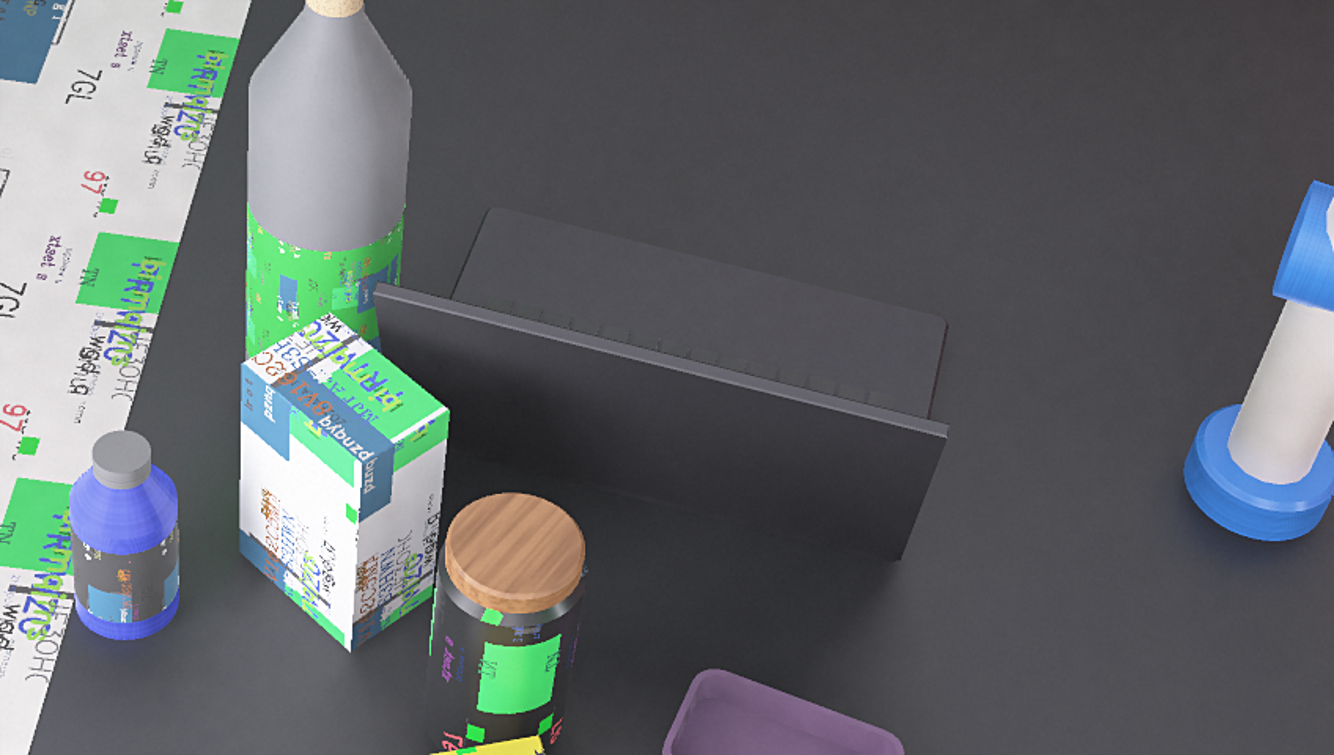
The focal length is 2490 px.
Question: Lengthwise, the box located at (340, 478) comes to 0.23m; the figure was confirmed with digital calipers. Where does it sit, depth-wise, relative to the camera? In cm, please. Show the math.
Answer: Real span = 23.0 cm, as given
Endpoints: (342, 644), (345, 324)
Span in the image = √((345 - 342)² + (644 - 324)²) = 320 px
Distance from the camera = focal length · real span / span in the image = 2490 · 23.0 / 320 = 179.0 cm
